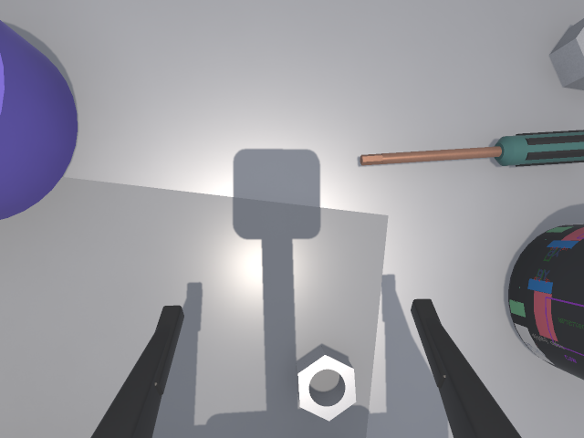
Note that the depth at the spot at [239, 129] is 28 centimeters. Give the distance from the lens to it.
That's 28 centimeters.
